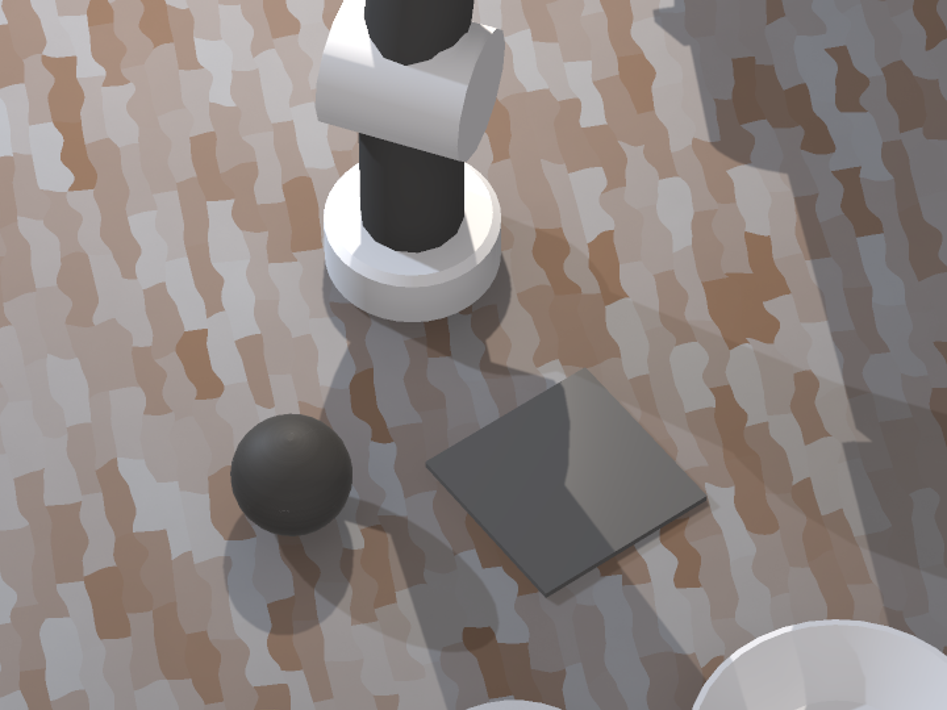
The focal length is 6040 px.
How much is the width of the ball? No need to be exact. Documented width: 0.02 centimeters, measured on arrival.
0.02 centimeters can't be right. It looks like about 6 centimeters.
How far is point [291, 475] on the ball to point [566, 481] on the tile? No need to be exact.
14 centimeters
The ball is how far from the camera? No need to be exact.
277 centimeters
